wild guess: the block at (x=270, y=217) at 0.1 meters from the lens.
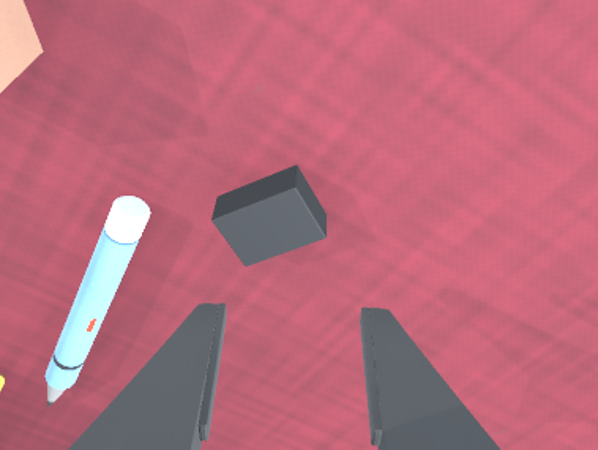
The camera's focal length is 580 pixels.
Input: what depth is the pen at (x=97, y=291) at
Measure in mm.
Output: 178
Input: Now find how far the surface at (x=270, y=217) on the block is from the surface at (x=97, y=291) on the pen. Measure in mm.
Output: 61
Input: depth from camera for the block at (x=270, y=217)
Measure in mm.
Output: 157
